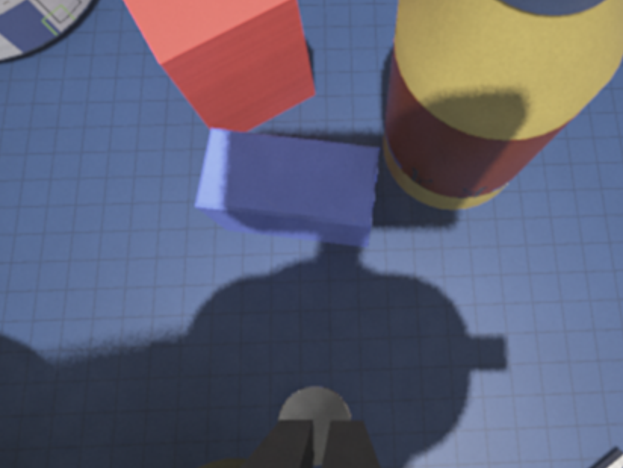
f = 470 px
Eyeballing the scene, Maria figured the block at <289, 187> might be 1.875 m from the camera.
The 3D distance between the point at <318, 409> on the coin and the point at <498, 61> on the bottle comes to 0.116 m.
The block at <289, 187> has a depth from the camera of 0.133 m.
